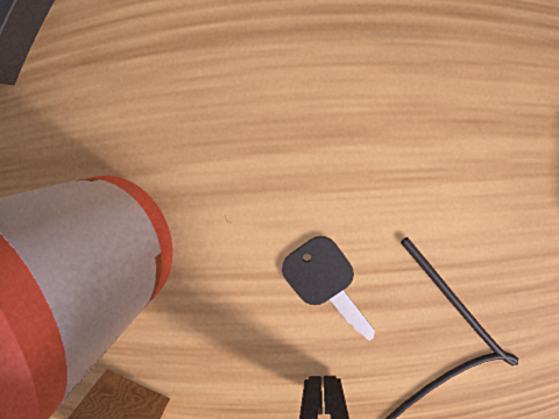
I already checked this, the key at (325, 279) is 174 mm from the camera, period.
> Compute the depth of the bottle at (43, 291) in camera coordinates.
approx. 84 mm
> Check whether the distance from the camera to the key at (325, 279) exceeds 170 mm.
yes
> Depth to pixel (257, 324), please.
approx. 184 mm
